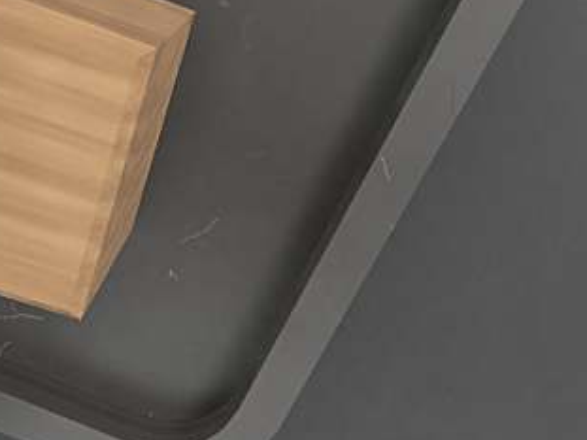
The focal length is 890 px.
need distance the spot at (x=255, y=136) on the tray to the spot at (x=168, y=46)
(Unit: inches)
Close to 1 in.

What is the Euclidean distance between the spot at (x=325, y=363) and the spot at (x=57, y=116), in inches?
I get 2.6 in.

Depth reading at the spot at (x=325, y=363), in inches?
5.4 in.

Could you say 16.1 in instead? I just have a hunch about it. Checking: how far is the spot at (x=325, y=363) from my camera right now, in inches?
5.4 in.

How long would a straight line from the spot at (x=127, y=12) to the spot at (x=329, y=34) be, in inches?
Around 1.1 in.

